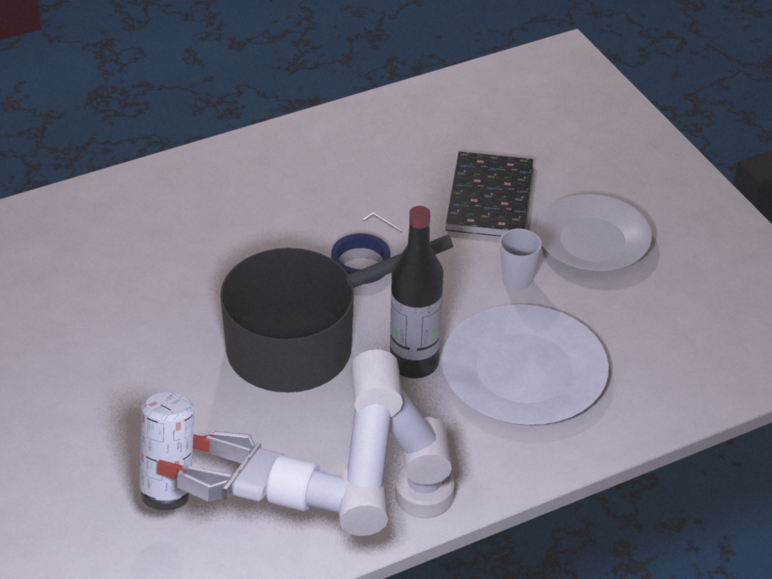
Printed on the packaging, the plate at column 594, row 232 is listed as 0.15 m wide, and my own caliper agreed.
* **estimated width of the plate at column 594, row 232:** 0.15 m
